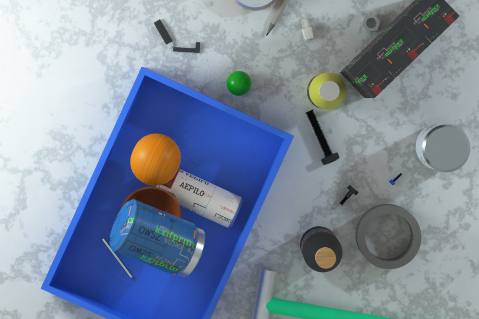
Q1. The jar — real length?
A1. ~0.14 m

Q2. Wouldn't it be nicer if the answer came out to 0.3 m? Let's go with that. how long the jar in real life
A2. ~0.14 m

